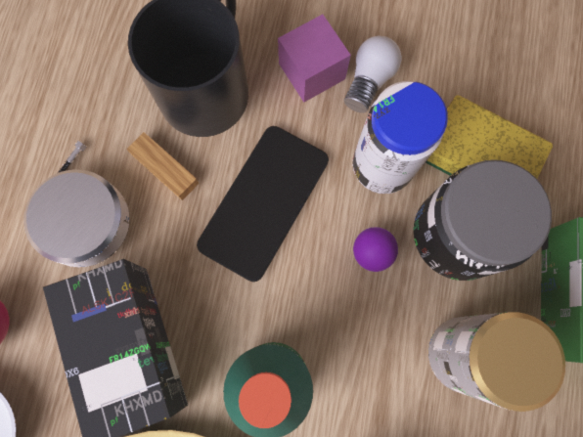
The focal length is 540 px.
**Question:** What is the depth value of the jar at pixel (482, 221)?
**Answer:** 408 millimeters.

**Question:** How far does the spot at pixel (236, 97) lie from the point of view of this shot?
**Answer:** 486 millimeters.

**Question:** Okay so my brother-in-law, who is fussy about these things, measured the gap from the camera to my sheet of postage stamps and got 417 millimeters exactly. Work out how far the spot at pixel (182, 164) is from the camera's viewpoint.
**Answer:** 522 millimeters.

